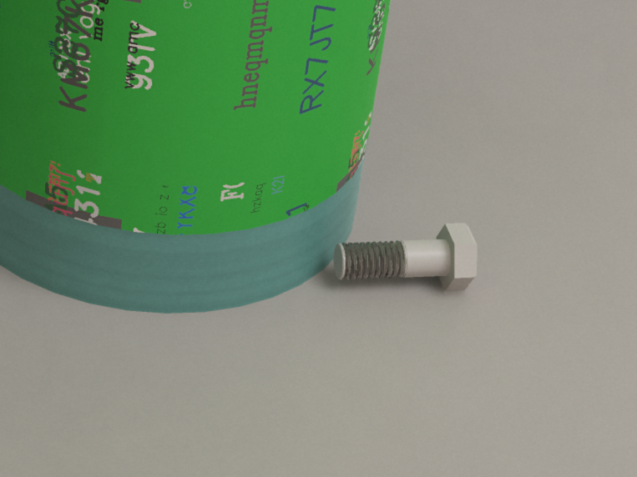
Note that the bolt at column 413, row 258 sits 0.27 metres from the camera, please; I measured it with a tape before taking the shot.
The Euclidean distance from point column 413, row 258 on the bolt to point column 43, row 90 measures 0.05 metres.
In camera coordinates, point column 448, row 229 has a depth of 0.27 metres.
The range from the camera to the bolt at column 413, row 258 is 0.27 metres.
